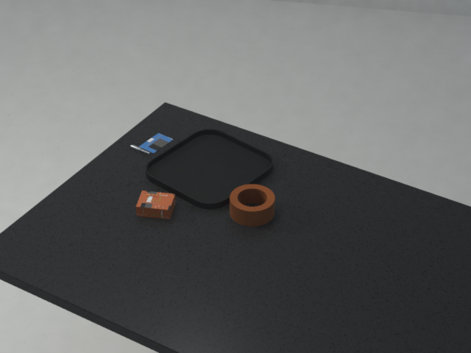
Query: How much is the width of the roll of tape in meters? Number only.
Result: 0.11
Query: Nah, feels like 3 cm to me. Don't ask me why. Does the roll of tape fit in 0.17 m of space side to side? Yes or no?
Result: Yes.
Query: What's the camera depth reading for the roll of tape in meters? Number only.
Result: 2.78
